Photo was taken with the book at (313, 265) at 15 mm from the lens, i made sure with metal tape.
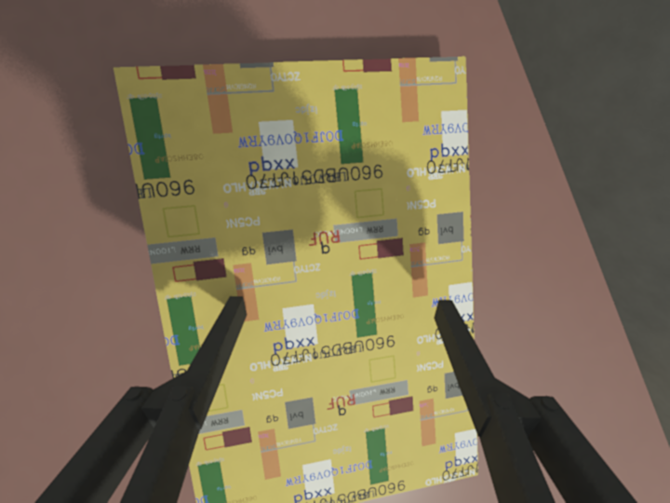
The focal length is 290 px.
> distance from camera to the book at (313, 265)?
That 15 mm doesn't fit this picture. I'd estimate 14.9 centimeters.
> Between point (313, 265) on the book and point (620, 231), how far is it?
~65.9 centimeters
